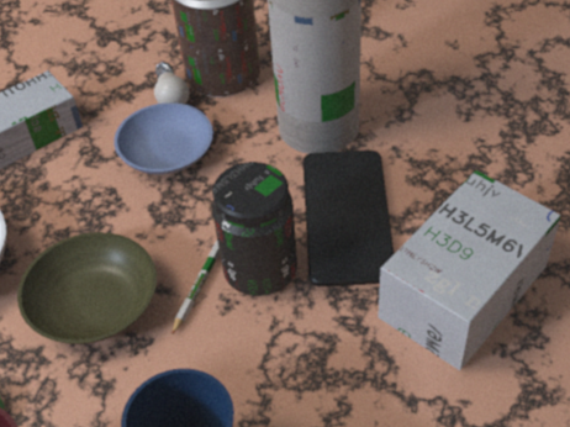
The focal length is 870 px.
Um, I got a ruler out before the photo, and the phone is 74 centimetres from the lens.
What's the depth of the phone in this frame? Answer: 74 centimetres
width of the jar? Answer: 5.8 centimetres
